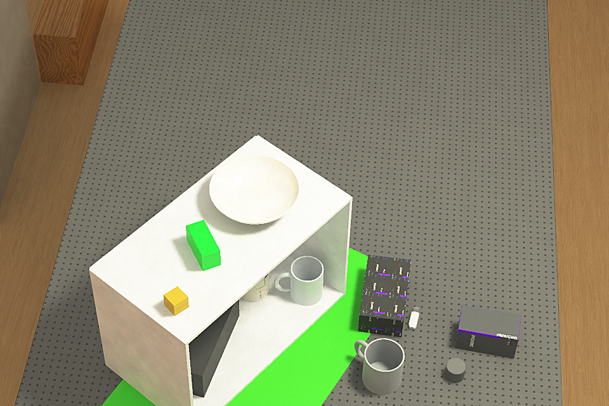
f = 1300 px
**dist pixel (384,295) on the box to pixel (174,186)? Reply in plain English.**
Going straight from pixel (384,295) on the box to pixel (174,186) covers 0.61 metres.

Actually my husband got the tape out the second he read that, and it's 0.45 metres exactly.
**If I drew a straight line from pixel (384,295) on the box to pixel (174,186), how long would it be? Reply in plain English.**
Straight-line distance, pixel (384,295) on the box to pixel (174,186): 0.45 metres.

